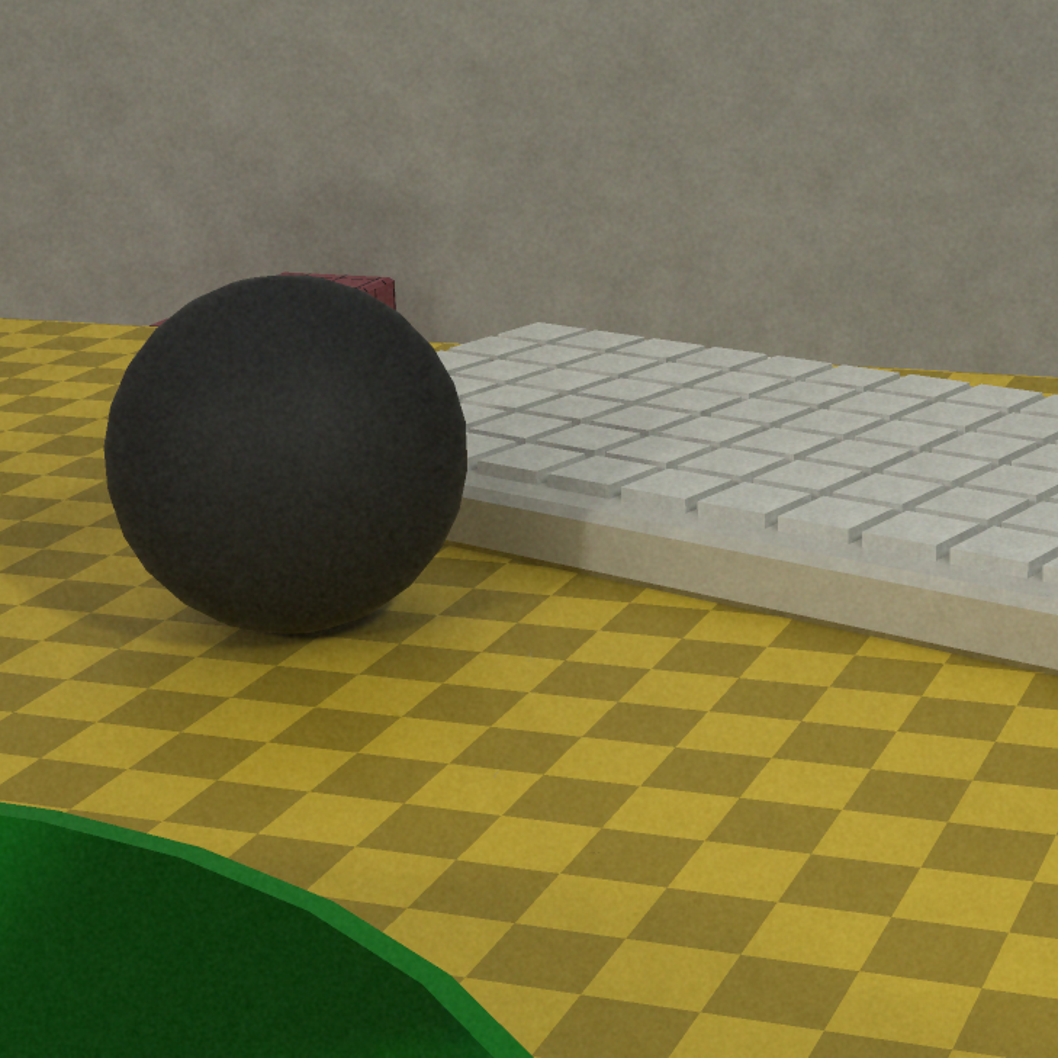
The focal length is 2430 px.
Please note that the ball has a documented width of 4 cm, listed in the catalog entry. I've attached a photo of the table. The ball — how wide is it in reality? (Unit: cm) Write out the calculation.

True span = 4.0 cm (from the question)
No estimate is needed, so the answer is 4.0 cm.
